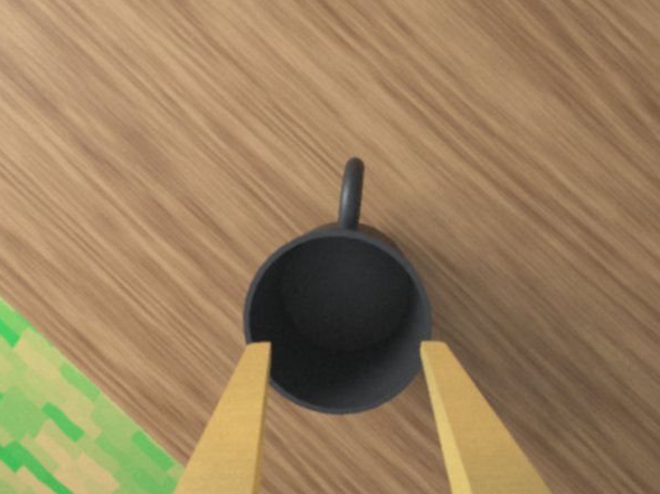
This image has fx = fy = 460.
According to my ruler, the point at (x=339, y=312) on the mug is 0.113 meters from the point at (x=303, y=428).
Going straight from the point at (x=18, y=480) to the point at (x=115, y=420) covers 0.37 meters.
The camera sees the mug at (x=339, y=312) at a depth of 0.394 meters.
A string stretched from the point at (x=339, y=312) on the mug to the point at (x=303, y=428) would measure 0.113 meters.
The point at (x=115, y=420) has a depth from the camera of 1.293 meters.
